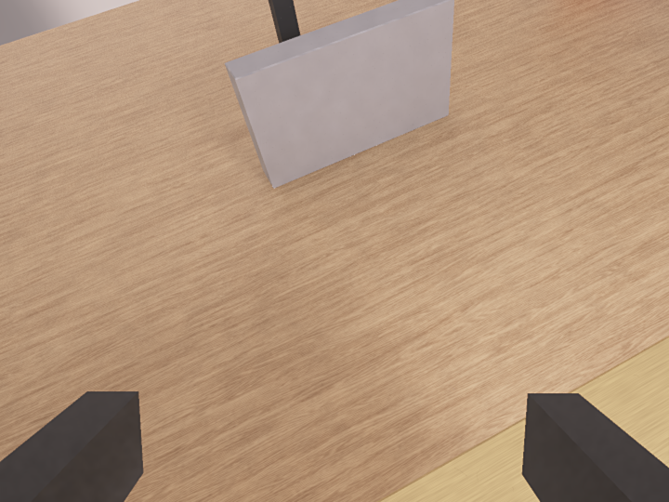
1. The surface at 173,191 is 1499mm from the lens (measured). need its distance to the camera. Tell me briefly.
1499mm.
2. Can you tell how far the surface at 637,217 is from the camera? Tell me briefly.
1118mm from the camera.
